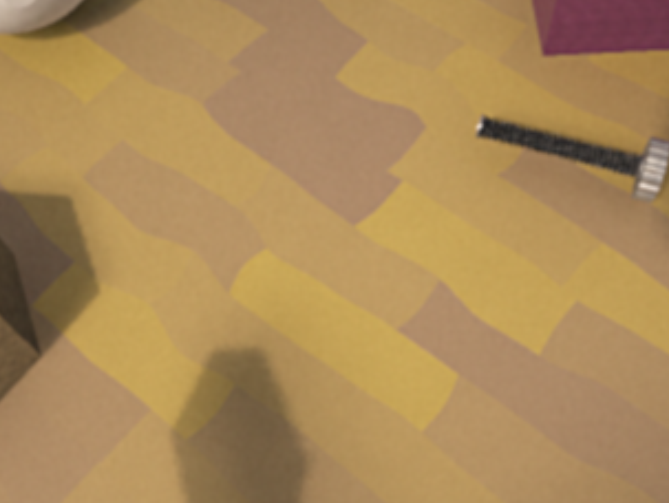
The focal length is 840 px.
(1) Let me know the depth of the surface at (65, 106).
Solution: 17.6 cm.
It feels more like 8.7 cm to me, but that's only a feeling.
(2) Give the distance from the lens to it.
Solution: 17.6 cm.
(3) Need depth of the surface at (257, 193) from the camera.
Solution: 16.4 cm.
